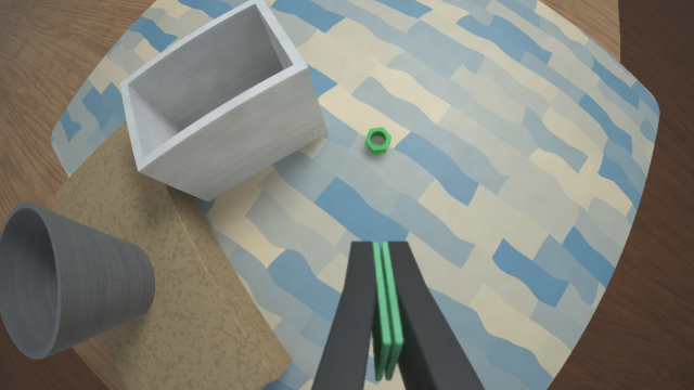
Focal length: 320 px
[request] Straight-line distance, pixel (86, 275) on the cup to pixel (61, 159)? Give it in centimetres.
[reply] 24.4 cm
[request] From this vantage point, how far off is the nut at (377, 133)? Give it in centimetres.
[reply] 21.7 cm
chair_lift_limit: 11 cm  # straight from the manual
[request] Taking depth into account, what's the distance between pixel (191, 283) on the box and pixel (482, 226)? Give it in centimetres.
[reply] 18.9 cm
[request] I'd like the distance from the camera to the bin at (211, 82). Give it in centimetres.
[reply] 19.8 cm
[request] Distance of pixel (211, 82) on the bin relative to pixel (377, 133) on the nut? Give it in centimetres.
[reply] 12.1 cm
